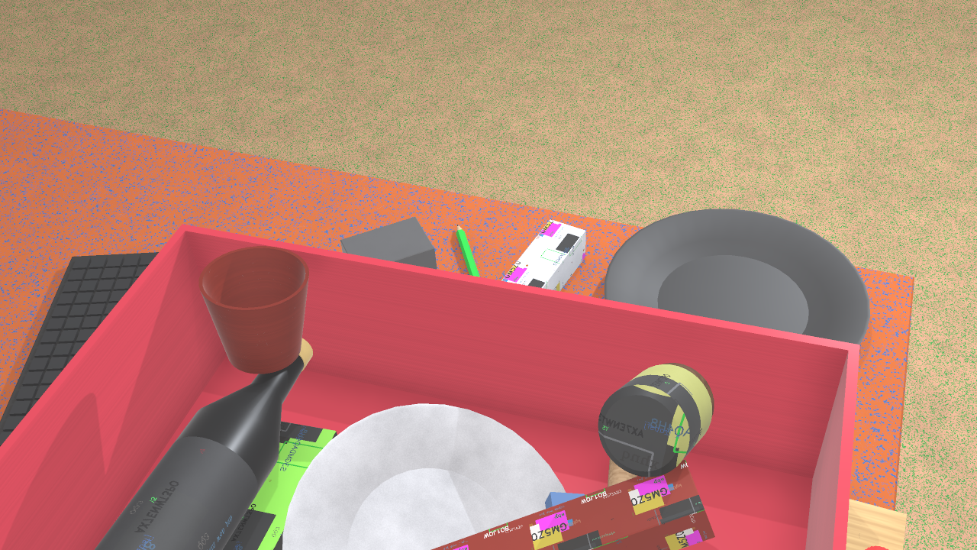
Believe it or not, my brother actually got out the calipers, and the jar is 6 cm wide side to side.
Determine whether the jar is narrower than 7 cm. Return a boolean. true
